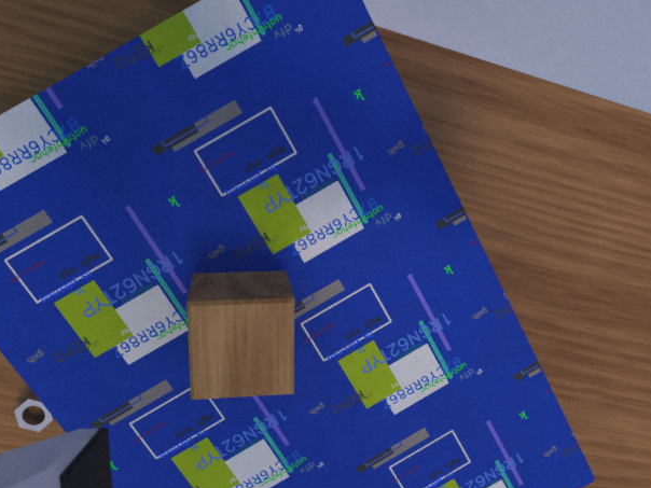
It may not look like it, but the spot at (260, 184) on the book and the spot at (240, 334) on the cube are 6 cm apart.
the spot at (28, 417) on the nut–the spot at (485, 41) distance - 26 cm.
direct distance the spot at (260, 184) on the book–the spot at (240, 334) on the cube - 6 cm.
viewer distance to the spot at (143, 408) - 24 cm.
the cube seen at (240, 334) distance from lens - 20 cm.
